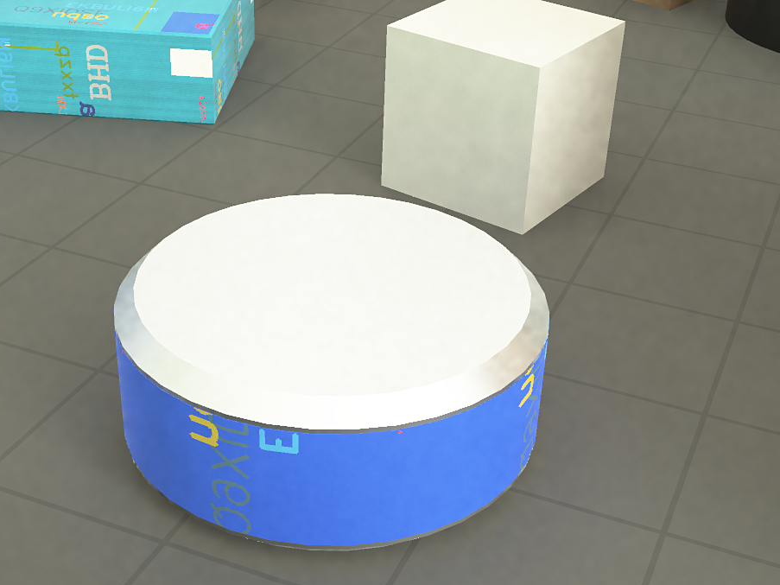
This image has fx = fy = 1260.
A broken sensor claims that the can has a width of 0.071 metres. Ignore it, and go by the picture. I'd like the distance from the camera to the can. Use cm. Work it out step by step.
Actual span ~ 8.0 cm
Edges: (118, 371), (543, 371)
Span in pixels = 543 - 118 = 425 px
Distance from the camera = focal length * actual span / span in pixels = 1260 * 8.0 / 425 = 23.7 cm
